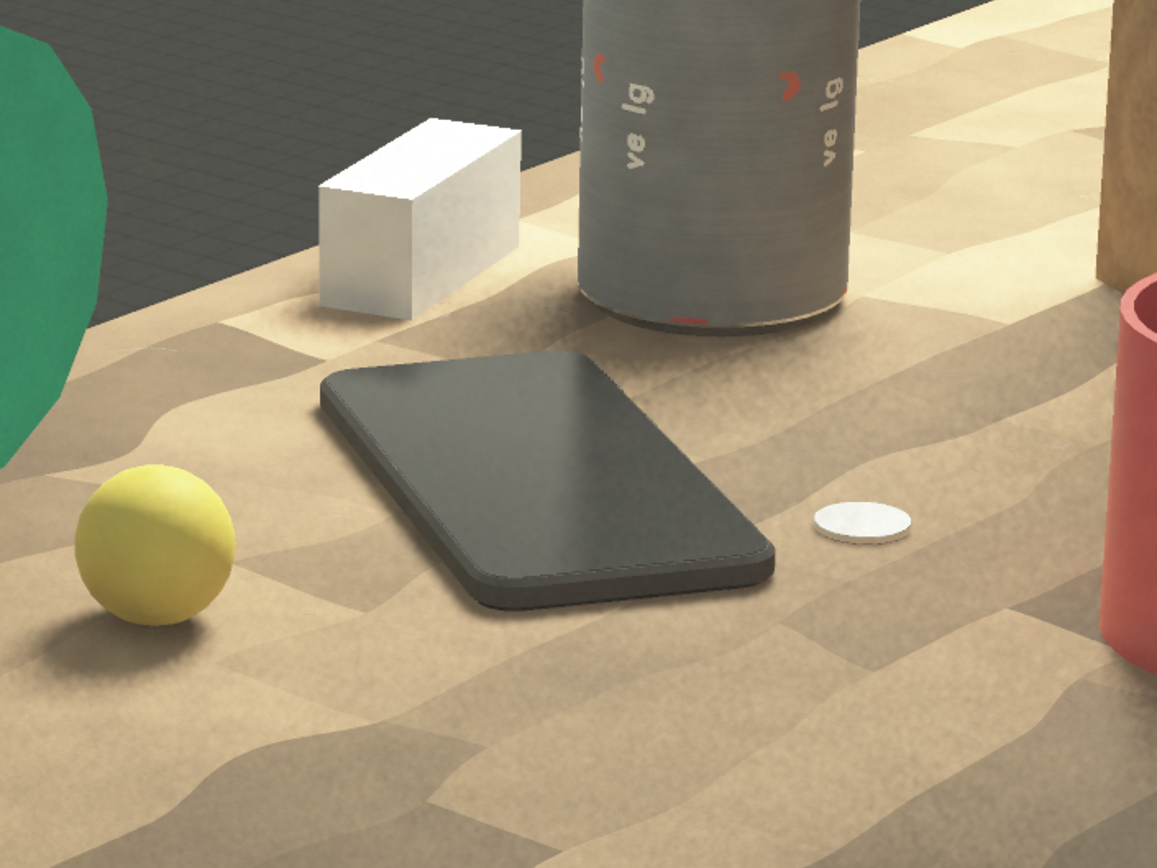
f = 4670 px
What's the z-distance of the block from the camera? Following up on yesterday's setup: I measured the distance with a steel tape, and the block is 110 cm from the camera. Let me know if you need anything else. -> 110 cm
